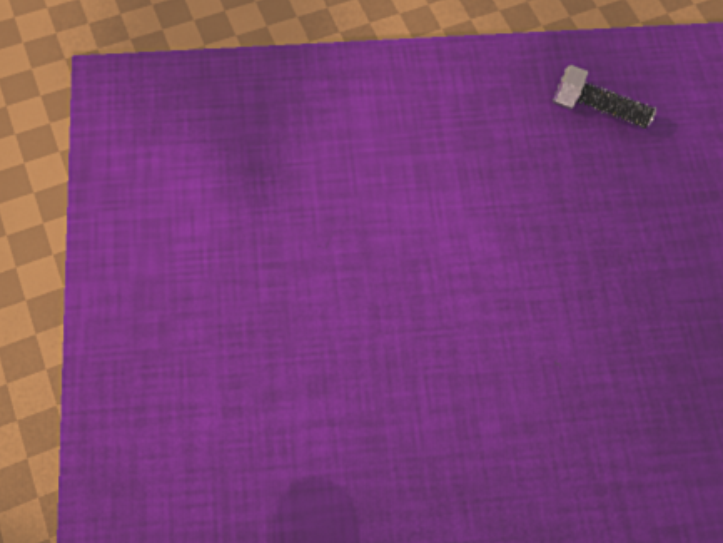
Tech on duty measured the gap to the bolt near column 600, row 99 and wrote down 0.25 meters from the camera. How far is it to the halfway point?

0.125 meters

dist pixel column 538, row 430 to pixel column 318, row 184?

0.094 meters

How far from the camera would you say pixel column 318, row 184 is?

0.241 meters

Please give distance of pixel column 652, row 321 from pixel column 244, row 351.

0.115 meters

